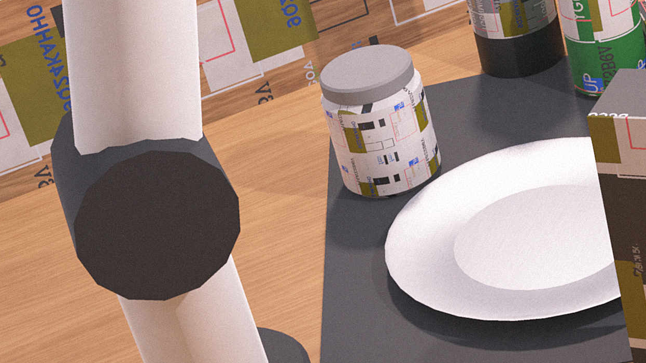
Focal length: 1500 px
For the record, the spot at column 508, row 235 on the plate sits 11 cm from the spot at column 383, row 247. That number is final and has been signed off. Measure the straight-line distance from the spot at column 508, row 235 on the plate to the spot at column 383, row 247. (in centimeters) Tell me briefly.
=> It's 11 cm.
